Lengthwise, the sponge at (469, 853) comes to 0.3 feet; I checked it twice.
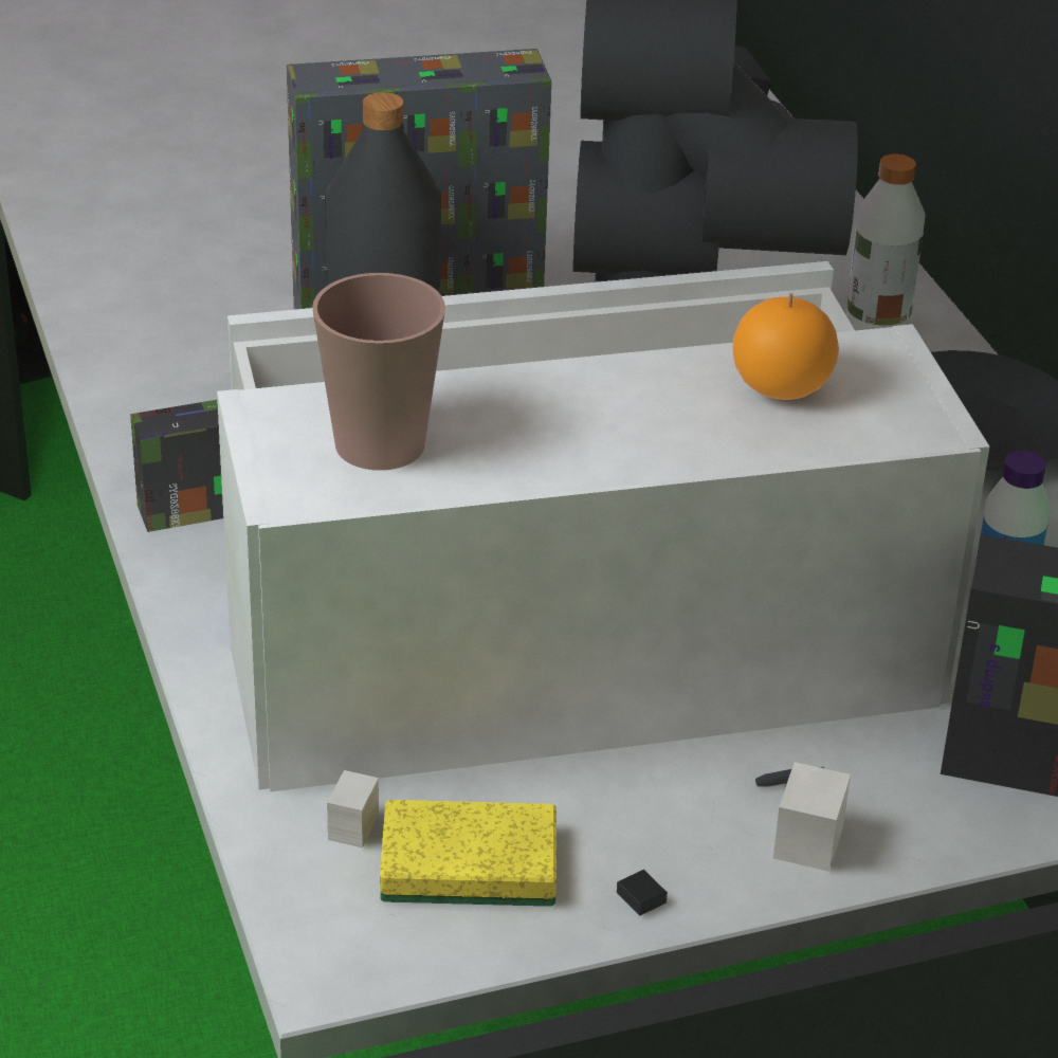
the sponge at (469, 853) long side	0.3 feet.
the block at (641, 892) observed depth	4.5 feet.
